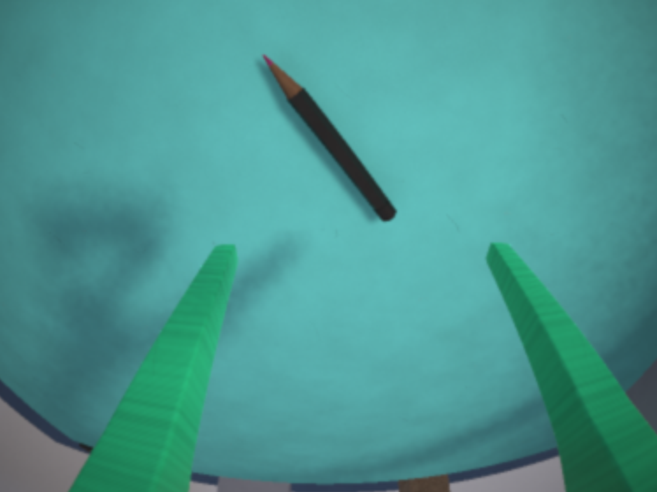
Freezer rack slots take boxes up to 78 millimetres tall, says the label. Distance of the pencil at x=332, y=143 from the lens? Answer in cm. 13.4cm
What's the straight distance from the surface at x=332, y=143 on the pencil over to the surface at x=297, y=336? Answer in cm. 13.9cm
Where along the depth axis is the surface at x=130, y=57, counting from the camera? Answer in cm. 11.5cm
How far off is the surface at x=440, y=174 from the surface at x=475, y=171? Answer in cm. 1.8cm
